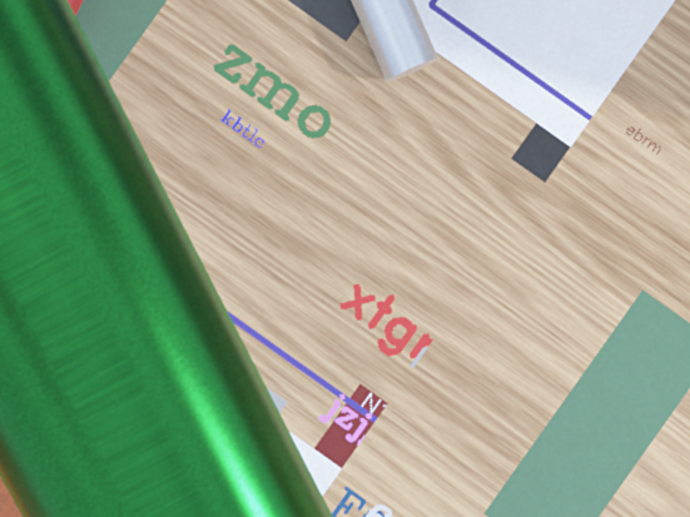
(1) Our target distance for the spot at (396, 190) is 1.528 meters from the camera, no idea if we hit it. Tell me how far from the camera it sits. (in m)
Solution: 1.116 meters.
